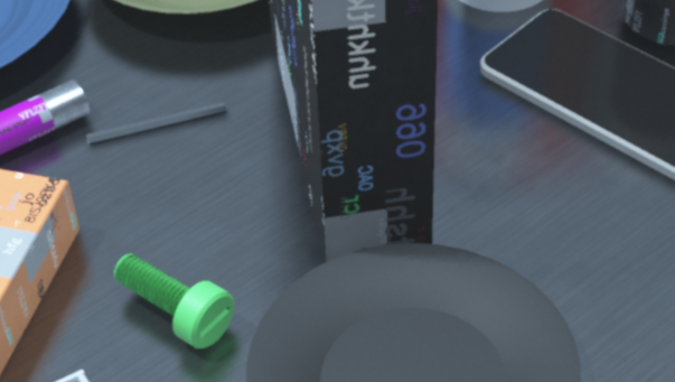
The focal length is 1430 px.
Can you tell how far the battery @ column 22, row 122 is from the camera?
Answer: approximately 785 mm
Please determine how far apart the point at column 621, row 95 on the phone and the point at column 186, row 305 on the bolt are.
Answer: approximately 285 mm
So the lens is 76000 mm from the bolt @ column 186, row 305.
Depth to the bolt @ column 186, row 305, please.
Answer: I think there's been a mix-up: it looks like 673 mm, not 76000 mm.
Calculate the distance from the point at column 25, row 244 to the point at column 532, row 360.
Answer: approximately 249 mm
